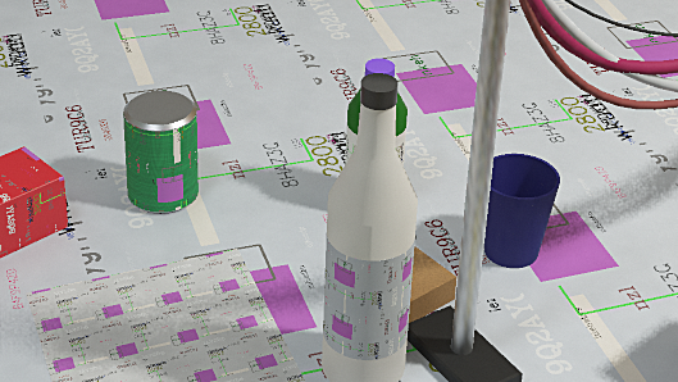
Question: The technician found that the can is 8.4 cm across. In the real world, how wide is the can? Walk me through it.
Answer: Real span: about 8.4 cm, as given
There's nothing to calculate: the width is 8.4 cm.
